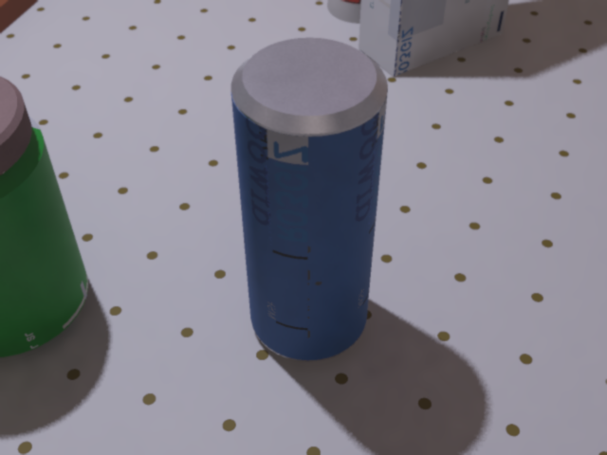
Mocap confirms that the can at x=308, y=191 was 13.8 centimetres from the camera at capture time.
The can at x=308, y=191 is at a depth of 13.8 centimetres.
